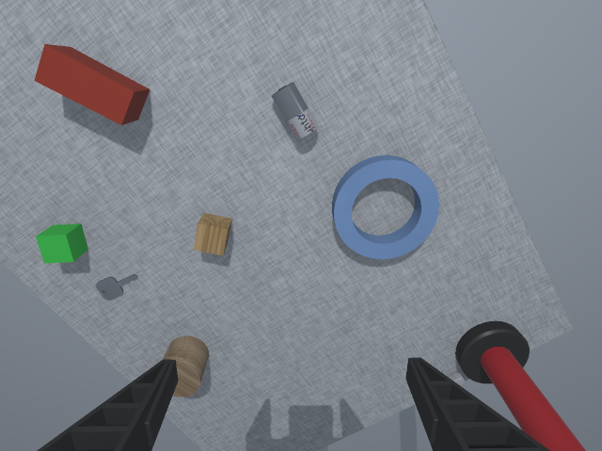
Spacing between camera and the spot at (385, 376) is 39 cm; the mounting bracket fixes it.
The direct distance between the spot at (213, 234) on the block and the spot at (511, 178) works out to 76.2 cm.
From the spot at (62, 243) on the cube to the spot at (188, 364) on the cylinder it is 14.3 cm.
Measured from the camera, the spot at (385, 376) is 39 cm away.
